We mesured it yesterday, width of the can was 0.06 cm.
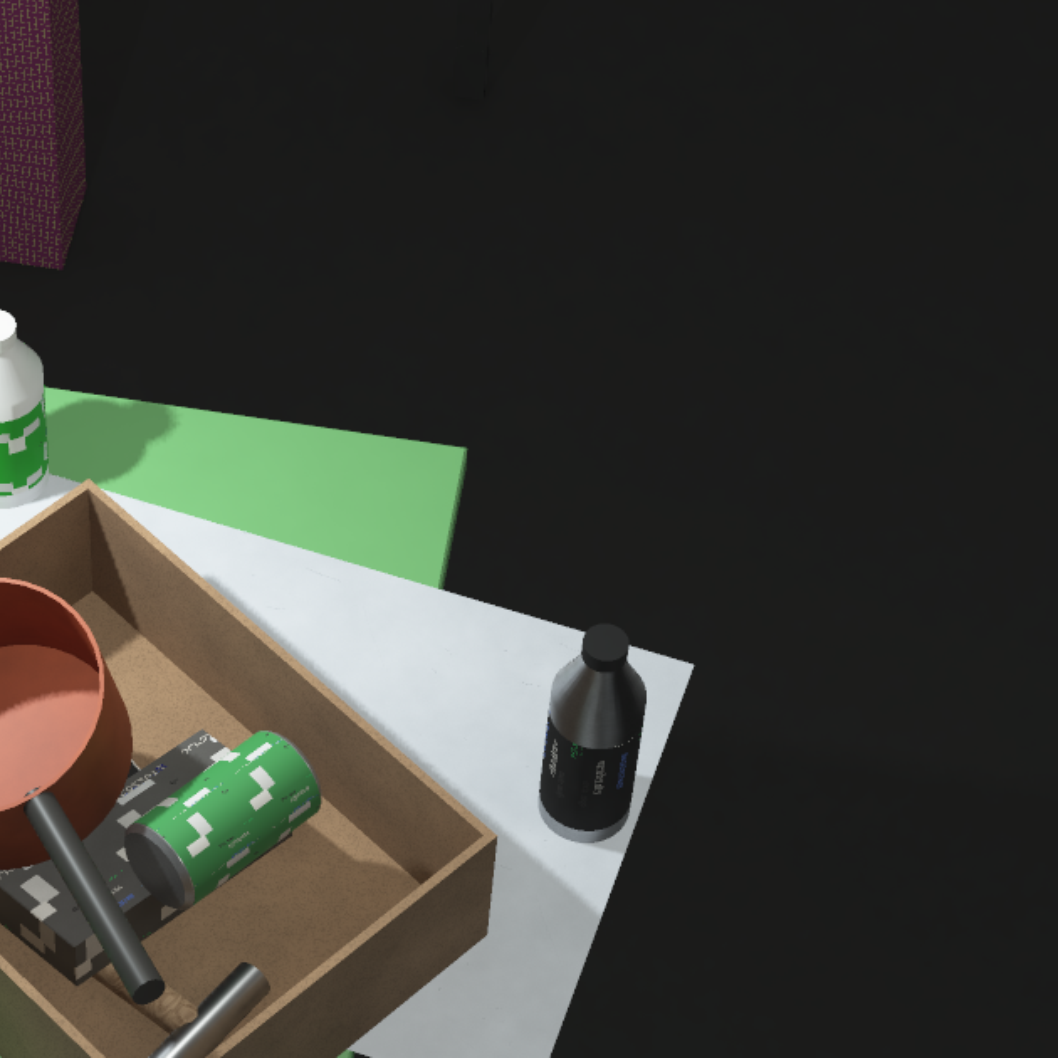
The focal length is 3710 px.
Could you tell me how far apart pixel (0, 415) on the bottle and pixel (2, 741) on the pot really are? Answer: Approximately 0.27m.
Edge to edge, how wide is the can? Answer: It looks closer to 0.06m, so I'd double-check that 0.06 cm.
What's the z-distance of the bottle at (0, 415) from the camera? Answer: Approximately 2.62m.
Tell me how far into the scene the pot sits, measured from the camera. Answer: Approximately 2.47m.
